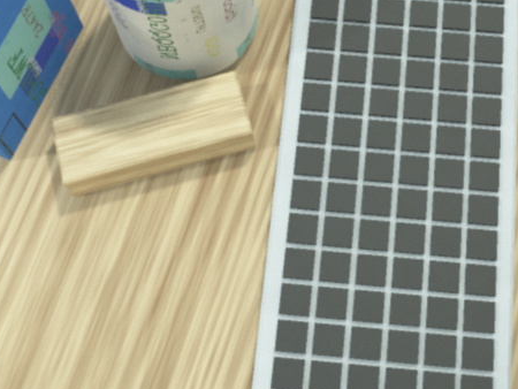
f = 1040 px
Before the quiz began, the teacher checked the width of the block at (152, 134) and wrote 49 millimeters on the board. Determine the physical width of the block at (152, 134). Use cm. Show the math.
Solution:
Actual span = 4.9 cm (your figure)
Answer: 4.9 cm
